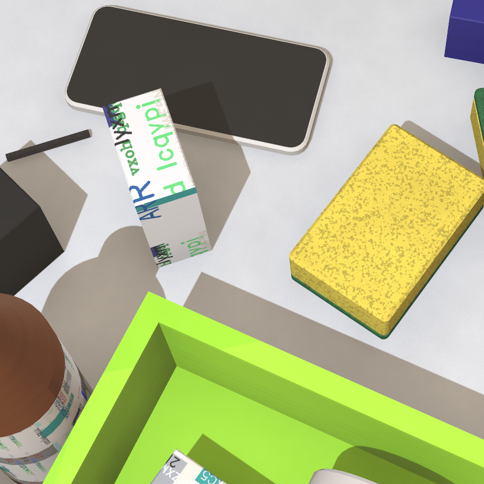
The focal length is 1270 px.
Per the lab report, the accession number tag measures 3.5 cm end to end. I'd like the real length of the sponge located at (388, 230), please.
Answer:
10.4 cm
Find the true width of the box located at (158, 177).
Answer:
3.1 cm
